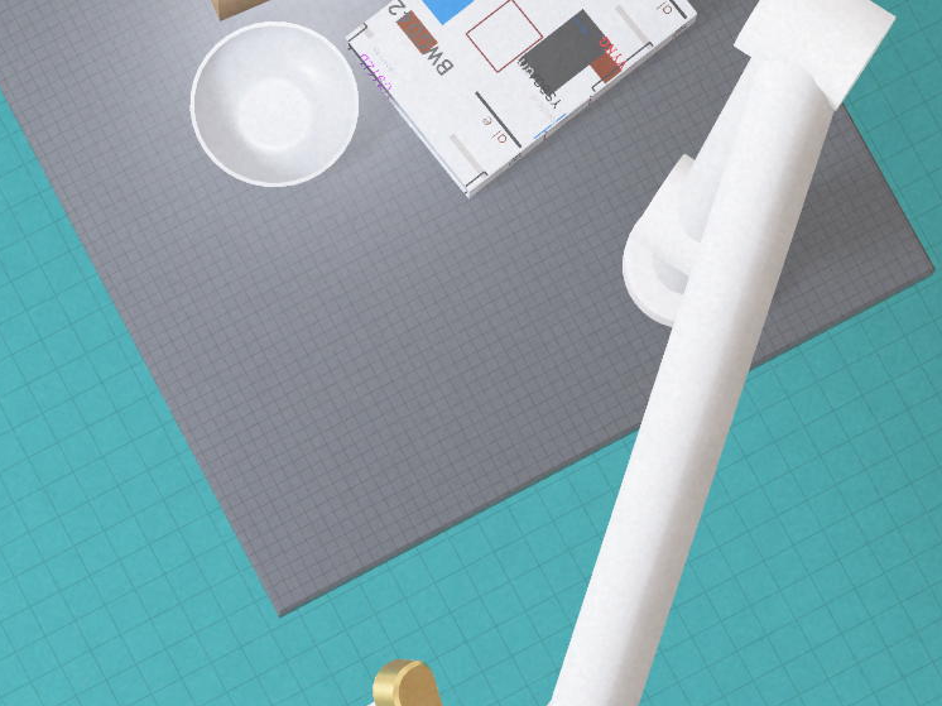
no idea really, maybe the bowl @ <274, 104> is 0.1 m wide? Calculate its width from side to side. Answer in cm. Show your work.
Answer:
Depth ≈ 331.8 cm
Edge pixels: (191, 104), (357, 104)
Size in pixels = 357 − 191 = 166 px
Focal length ≈ 4360 px
True size = depth × size in pixels ÷ focal length = 331.8 × 166 ÷ 4360 = 12.6 cm
